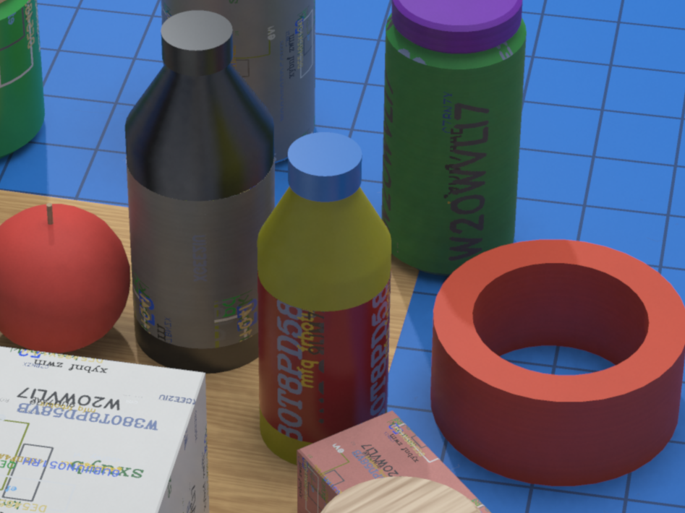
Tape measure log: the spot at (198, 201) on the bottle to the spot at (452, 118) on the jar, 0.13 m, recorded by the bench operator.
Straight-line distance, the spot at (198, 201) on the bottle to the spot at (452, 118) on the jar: 0.13 m.
